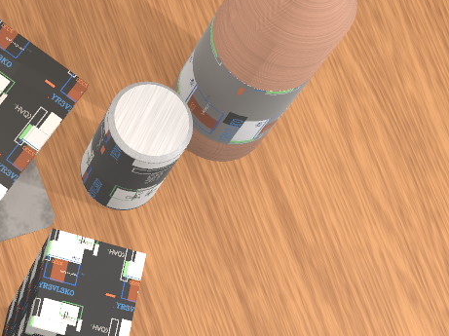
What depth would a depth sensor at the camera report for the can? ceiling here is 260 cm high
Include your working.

Real span: about 6.4 cm
Opposite edges: (100, 122), (170, 169)
Span in the image = sqrt((170 - 100)^2 + (169 - 122)^2) = 84 px
Focal length: about 1790 px
Depth = focal length * real span / span in the image = 1790 * 6.4 / 84 = 136.4 cm
